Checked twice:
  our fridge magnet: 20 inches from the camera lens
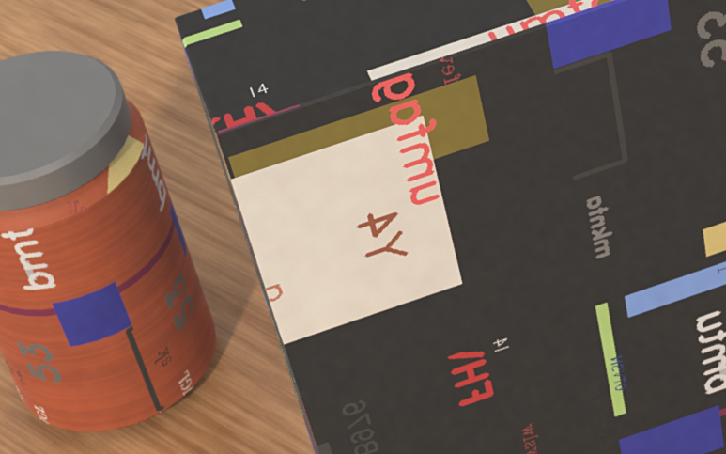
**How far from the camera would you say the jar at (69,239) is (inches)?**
29 inches

